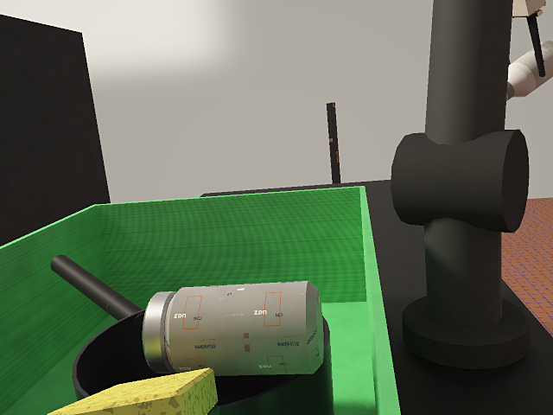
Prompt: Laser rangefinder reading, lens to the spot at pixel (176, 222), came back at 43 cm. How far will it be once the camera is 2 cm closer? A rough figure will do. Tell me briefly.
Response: That comes to 41 cm.

